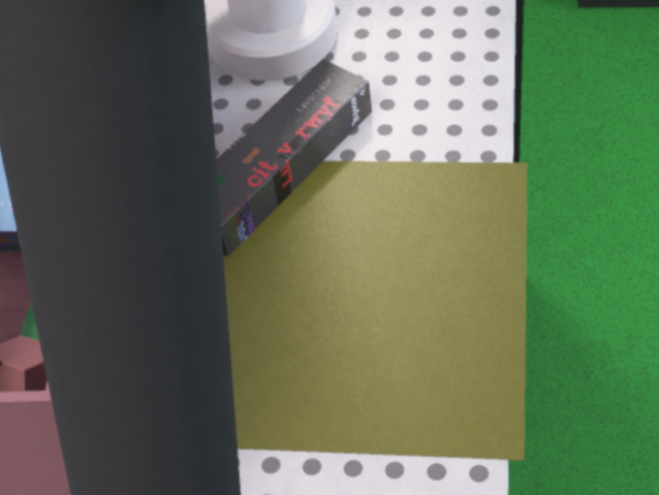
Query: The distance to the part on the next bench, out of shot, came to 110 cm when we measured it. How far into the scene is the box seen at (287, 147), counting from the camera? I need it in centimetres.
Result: Roughly 102.5 cm.
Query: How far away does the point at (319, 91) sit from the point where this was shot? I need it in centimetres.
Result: Roughly 105.9 cm.
